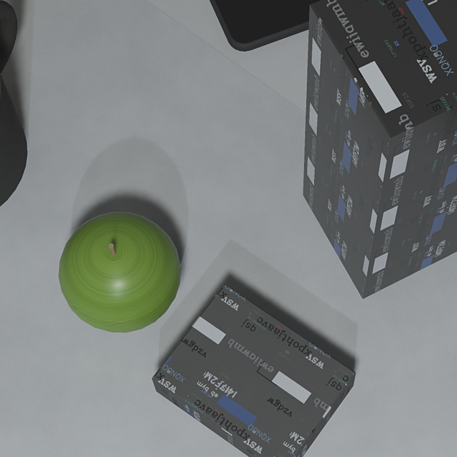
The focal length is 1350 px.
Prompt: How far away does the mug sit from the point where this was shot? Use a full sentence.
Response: The mug is at a depth of 719 mm.

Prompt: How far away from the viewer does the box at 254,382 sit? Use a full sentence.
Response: The box at 254,382 has a depth from the camera of 705 mm.

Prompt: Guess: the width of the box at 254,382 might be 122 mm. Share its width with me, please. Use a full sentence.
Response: Edge to edge, the box at 254,382 spans 87 mm.

